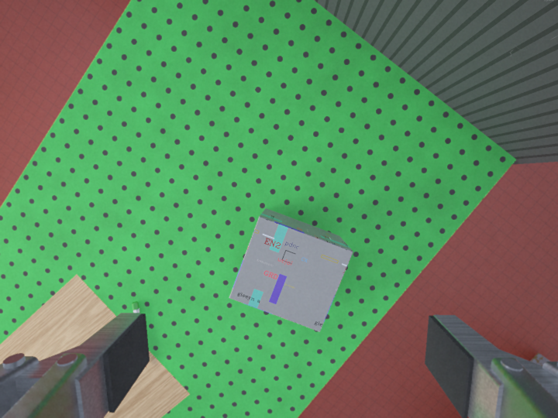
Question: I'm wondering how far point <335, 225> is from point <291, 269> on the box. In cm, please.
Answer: 12.7

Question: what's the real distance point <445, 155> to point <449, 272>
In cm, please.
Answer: 113.2

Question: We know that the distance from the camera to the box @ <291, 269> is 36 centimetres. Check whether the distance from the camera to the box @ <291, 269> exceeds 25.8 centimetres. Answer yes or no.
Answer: yes

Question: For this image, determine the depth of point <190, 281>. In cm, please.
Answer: 46.9

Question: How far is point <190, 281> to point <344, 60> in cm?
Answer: 41.7

